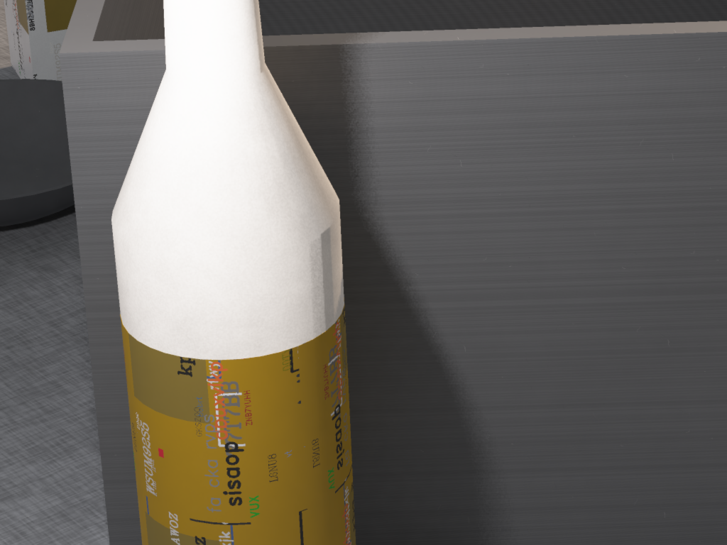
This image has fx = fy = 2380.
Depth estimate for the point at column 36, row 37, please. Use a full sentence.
The camera sees the point at column 36, row 37 at a depth of 1.349 m.
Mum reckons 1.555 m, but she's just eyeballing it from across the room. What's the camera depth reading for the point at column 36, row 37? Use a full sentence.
The range from the camera to the point at column 36, row 37 is 1.349 m.
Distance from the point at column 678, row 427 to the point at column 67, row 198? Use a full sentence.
The 3D distance between the point at column 67, row 198 and the point at column 678, row 427 comes to 0.41 m.
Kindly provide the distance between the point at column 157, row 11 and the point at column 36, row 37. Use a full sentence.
As the crow flies, the point at column 157, row 11 to the point at column 36, row 37 is 0.312 m.
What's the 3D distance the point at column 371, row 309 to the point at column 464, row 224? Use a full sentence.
The distance from the point at column 371, row 309 to the point at column 464, row 224 is 0.048 m.
